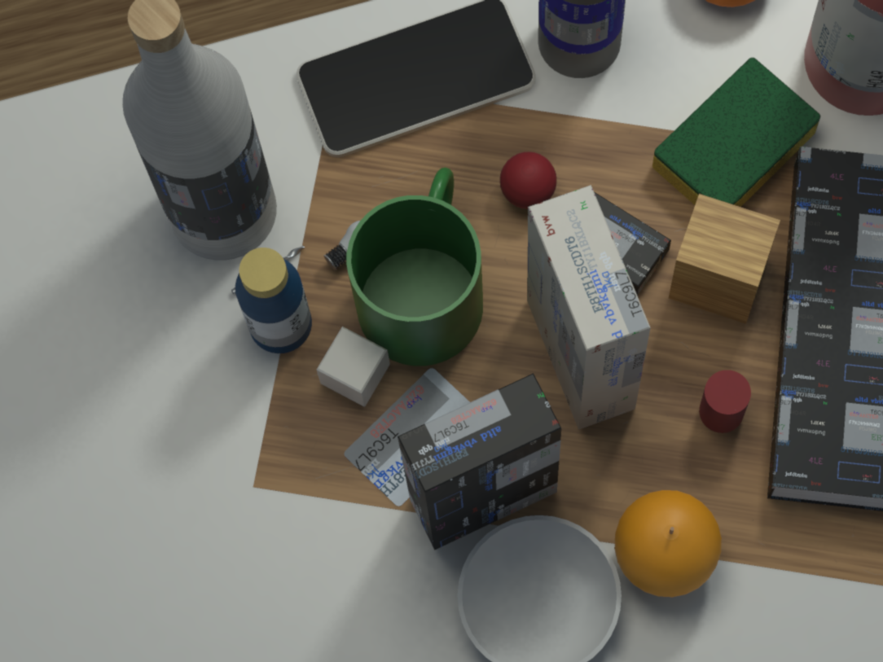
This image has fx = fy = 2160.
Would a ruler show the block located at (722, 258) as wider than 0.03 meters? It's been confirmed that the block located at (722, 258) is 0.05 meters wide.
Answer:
Yes.
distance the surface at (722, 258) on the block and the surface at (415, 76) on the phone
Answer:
Straight line: 0.25 meters.
